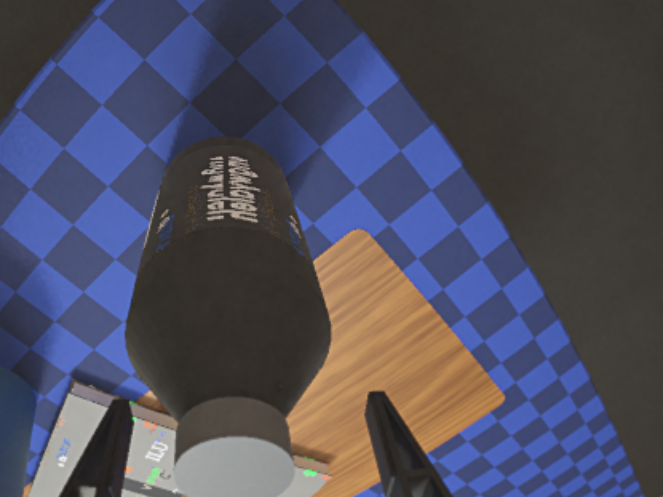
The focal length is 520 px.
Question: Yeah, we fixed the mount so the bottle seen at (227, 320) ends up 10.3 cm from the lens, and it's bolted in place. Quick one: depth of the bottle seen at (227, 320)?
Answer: 10.3 cm.

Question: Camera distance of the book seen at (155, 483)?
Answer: Depth: 26 cm.

